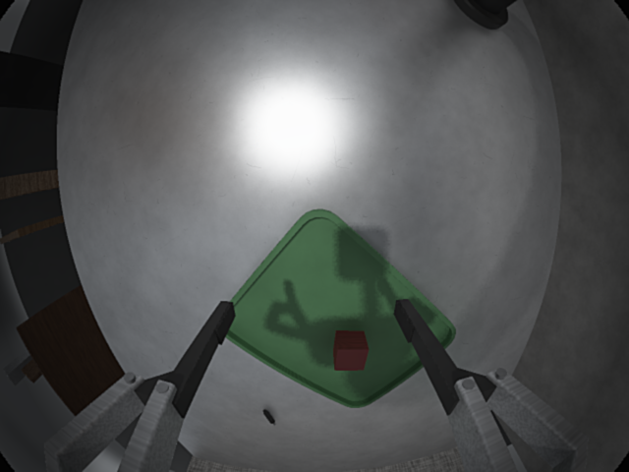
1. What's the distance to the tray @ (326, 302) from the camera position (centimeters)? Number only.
25.9
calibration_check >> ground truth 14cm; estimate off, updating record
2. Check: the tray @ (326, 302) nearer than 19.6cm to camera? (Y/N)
Y
